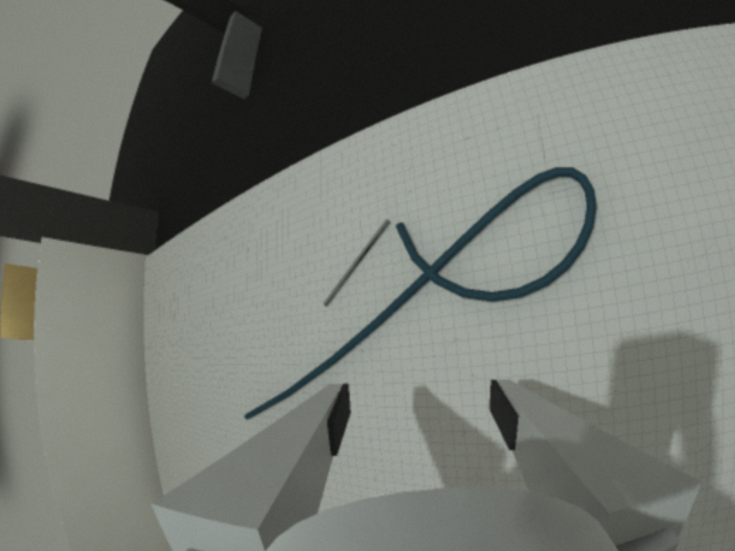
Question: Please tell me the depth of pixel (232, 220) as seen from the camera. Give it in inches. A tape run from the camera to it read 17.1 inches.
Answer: 17.1 inches

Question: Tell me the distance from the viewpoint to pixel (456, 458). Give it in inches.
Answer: 9.1 inches

